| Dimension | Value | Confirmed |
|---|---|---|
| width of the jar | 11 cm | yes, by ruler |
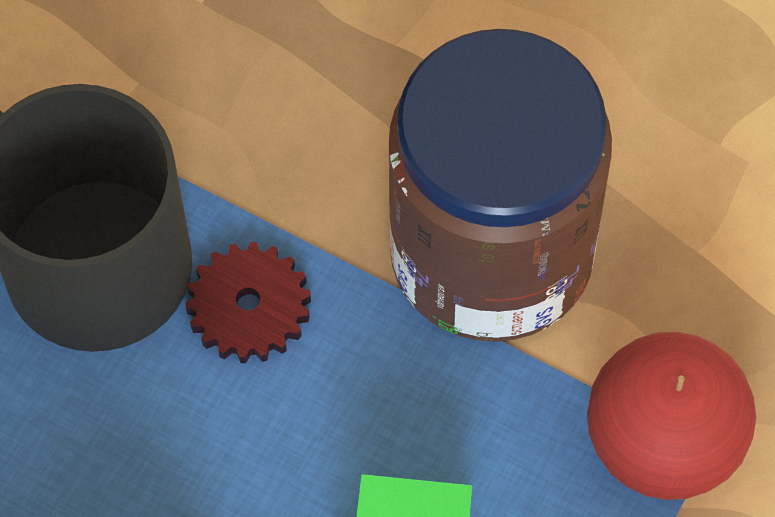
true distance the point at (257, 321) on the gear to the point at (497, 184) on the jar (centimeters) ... 20
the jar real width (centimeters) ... 11
